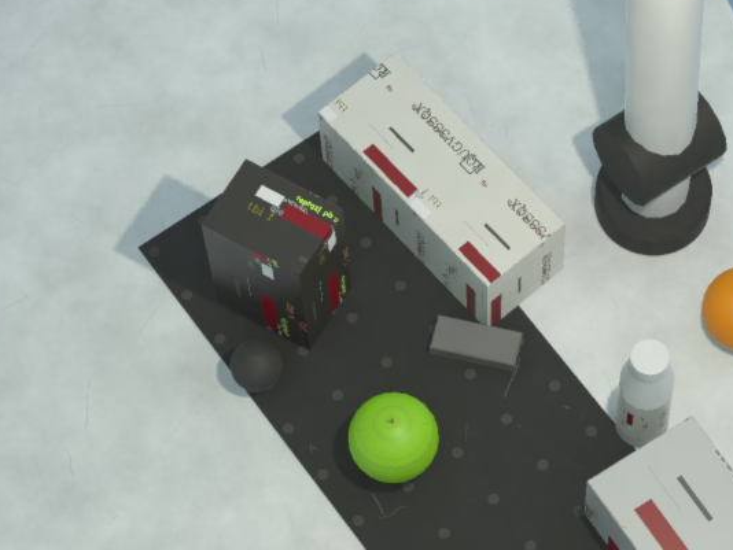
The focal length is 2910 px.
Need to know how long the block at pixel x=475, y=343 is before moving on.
approx. 7 centimeters
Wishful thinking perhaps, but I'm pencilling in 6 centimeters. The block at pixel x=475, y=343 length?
approx. 7 centimeters
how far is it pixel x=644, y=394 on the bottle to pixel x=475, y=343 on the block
approx. 18 centimeters
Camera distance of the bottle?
approx. 228 centimeters
